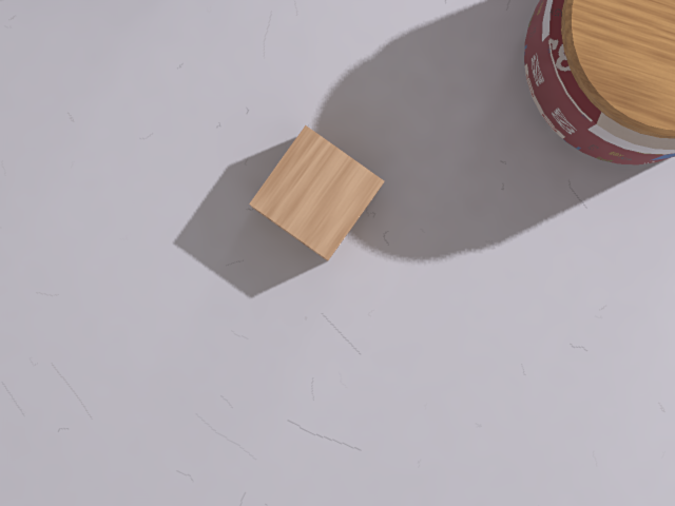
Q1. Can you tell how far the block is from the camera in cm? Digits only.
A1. 77.4

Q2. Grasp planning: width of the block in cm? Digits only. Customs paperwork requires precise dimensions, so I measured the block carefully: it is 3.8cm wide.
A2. 3.8

